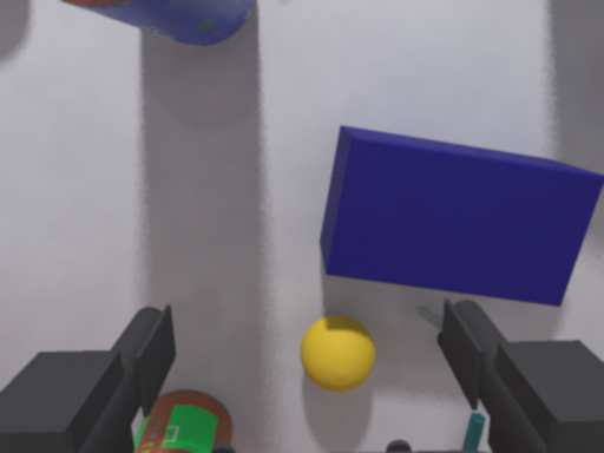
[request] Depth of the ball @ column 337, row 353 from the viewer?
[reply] About 9.2 inches
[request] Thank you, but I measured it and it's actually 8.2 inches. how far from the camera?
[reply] 8.2 inches
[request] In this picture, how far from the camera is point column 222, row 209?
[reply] About 8.7 inches
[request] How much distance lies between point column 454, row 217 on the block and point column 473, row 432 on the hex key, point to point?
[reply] About 5.4 inches
